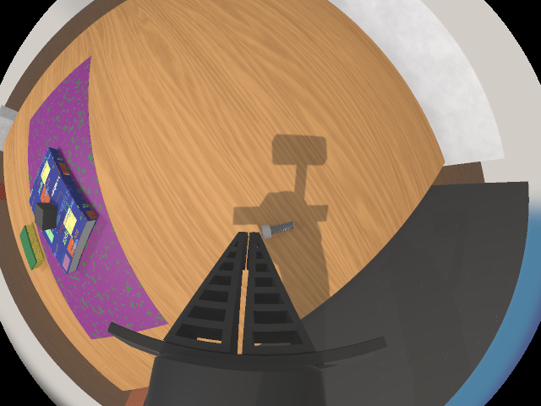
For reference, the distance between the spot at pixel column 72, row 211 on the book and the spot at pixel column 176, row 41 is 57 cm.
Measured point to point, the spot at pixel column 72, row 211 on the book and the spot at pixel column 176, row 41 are 57 cm apart.
